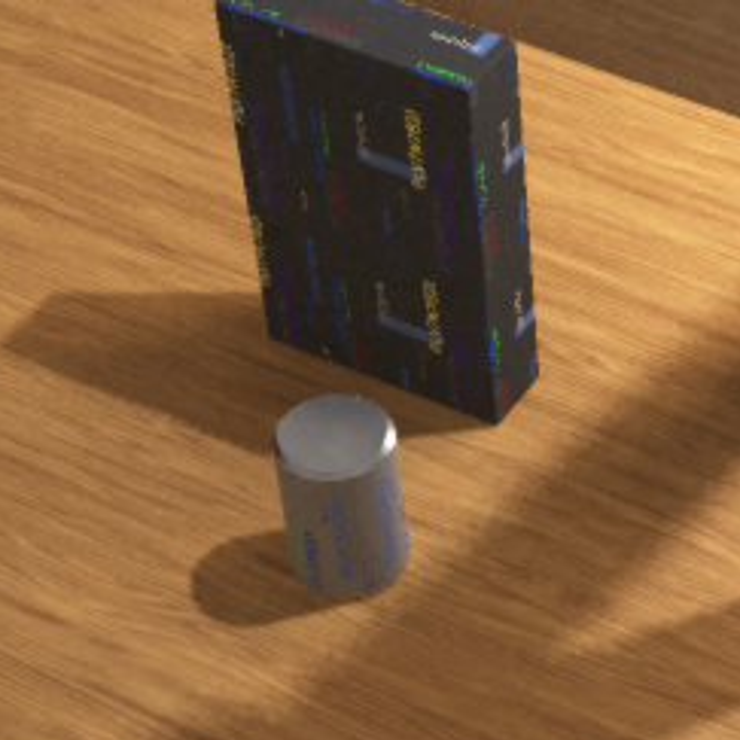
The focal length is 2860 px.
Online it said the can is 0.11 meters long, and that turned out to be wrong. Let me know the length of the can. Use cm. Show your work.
Depth ≈ 174.0 cm
Opposite edges: (327, 398), (355, 594)
Size in the image = √((355 - 327)² + (594 - 398)²) = 198 px
Actual size = depth × size in the image / focal length = 174.0 × 198 / 2860 = 12.0 cm
